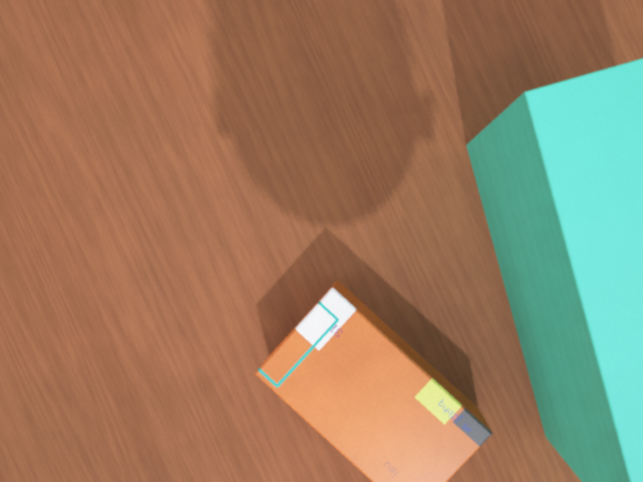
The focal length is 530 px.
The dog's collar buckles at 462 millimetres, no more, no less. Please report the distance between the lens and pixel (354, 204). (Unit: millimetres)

241 millimetres

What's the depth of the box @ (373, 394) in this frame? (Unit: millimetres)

212 millimetres

